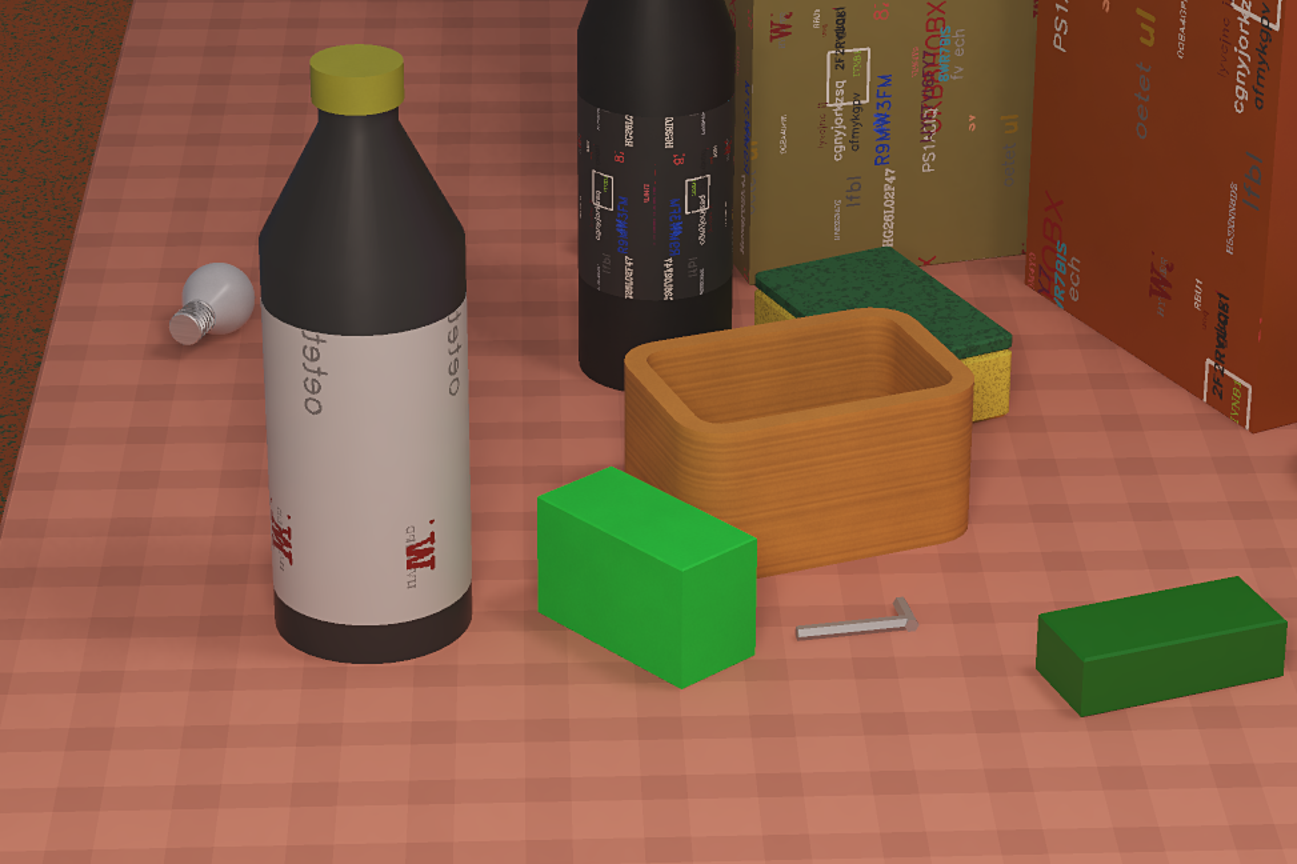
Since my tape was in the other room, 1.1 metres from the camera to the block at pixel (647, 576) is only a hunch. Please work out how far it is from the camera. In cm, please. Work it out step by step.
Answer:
Real span ~ 8.4 cm
Edges: (538, 523), (755, 631)
Span in pixels = sqrt((755 - 538)**2 + (631 - 523)**2) = 242 px
Focal length ~ 3880 px
Distance = focal length * real span / span in pixels = 3880 * 8.4 / 242 = 134.7 cm
